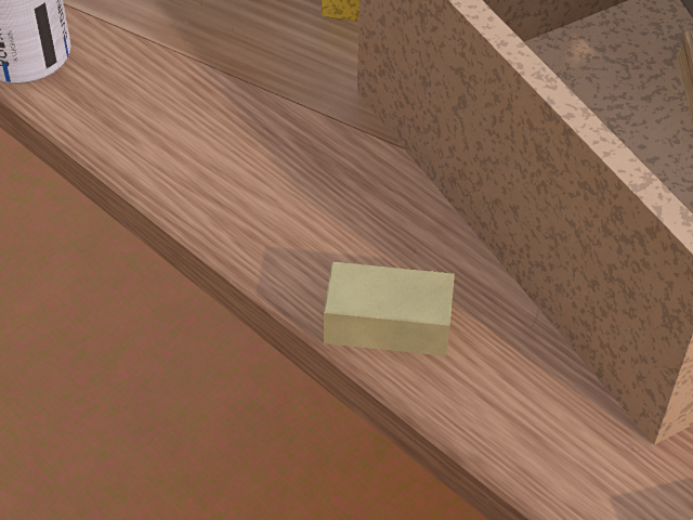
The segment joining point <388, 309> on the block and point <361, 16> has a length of 16.9 cm.
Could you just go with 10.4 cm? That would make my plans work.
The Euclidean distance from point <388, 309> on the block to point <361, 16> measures 16.9 cm.
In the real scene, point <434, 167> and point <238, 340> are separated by 71.6 cm, point to point.
